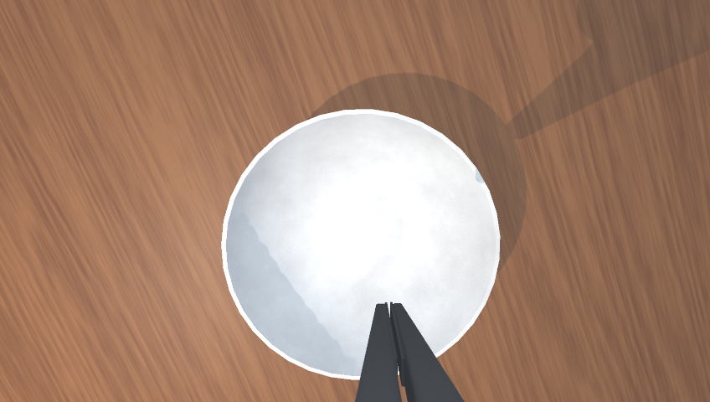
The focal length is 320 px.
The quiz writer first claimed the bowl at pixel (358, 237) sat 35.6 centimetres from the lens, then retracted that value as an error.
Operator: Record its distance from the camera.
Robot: About 28.2 centimetres.
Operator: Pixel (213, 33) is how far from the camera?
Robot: About 26.1 centimetres.
